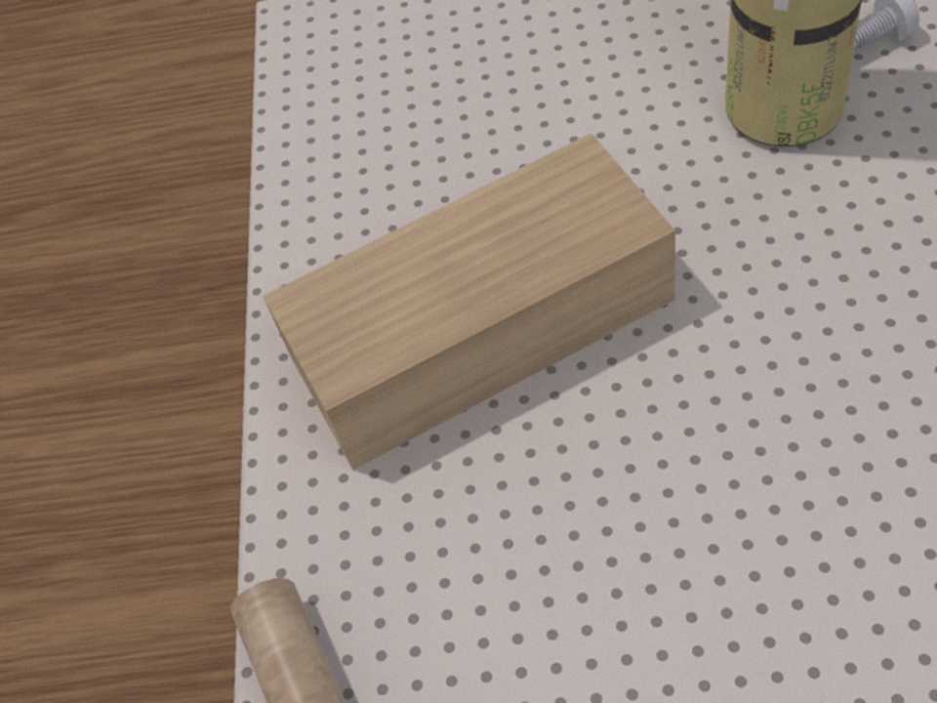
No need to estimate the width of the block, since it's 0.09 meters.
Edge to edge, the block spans 0.09 meters.
